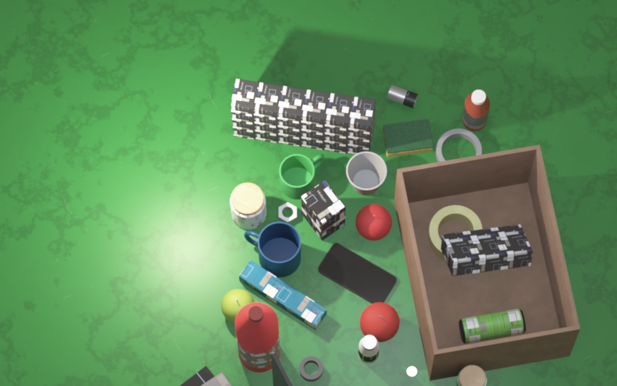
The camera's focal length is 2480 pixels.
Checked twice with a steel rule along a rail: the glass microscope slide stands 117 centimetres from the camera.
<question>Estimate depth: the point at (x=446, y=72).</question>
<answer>542 centimetres</answer>
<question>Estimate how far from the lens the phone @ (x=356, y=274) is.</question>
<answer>527 centimetres</answer>
